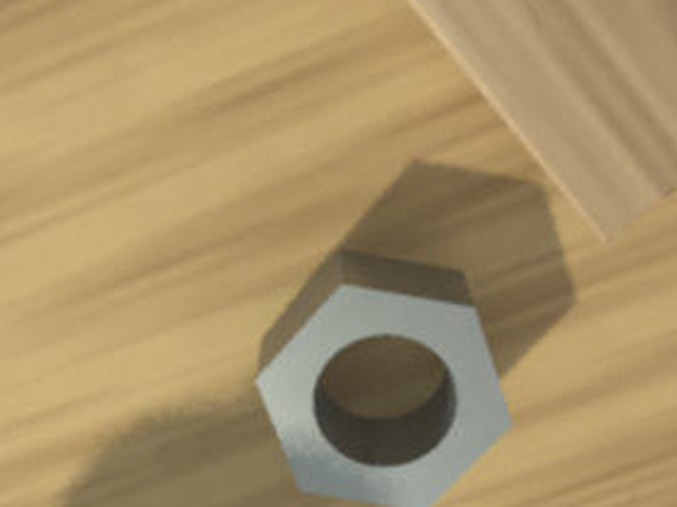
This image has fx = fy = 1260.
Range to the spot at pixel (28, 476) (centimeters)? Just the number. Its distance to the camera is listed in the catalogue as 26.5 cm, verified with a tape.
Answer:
26.5
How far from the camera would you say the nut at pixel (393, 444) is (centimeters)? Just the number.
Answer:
24.9
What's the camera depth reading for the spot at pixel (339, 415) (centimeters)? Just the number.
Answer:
25.6
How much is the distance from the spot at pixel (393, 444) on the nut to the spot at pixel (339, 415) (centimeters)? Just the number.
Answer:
1.4
